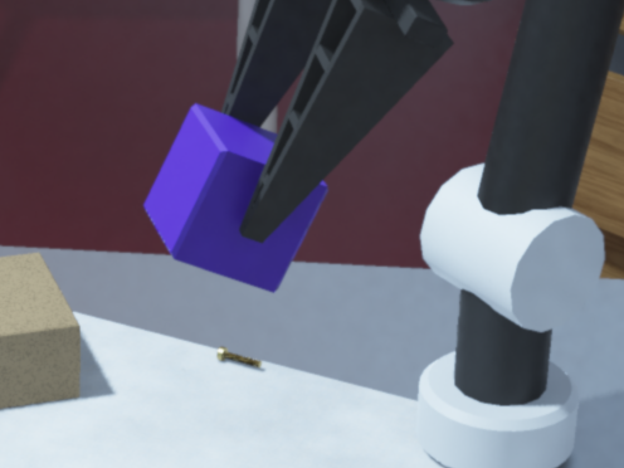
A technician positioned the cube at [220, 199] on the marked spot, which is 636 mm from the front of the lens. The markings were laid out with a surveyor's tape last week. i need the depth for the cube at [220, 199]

636 mm.

